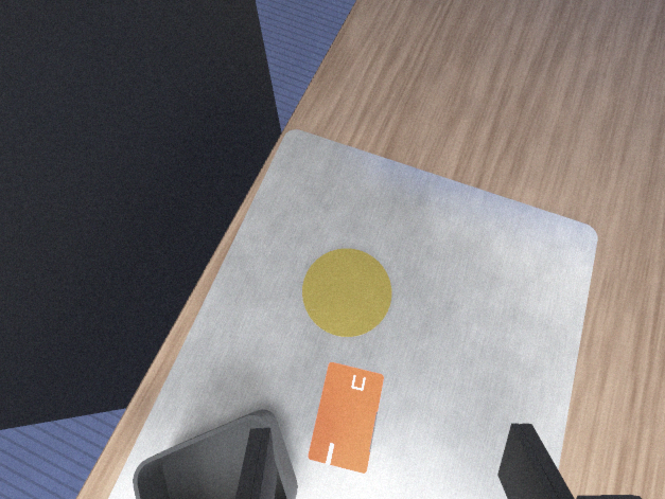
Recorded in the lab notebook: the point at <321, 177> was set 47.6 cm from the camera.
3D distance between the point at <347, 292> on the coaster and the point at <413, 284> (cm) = 7.6
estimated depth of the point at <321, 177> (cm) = 47.6
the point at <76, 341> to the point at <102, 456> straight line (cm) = 56.3
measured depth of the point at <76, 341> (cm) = 83.6
